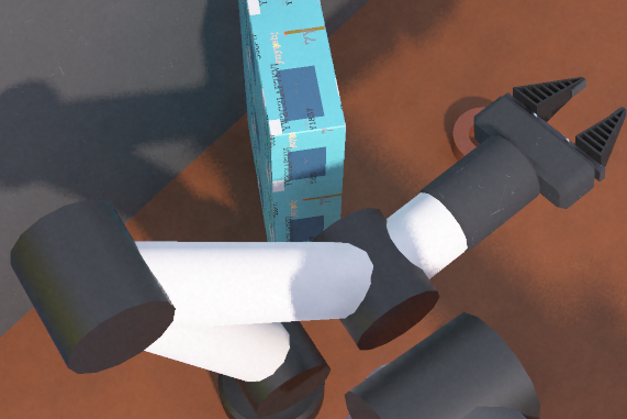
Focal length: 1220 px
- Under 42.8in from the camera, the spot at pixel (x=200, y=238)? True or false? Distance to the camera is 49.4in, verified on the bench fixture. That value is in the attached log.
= False.
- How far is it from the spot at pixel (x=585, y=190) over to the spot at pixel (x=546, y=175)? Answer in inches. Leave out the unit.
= 1.5
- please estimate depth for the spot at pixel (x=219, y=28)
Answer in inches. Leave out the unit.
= 45.5
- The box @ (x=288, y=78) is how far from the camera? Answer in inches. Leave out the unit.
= 37.4
